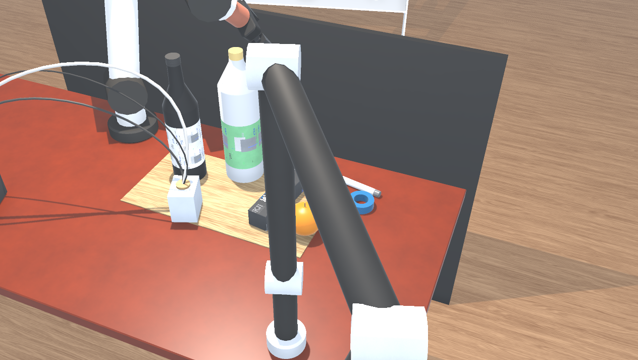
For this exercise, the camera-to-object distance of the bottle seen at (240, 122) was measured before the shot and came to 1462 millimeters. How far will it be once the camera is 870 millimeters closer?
592 millimeters
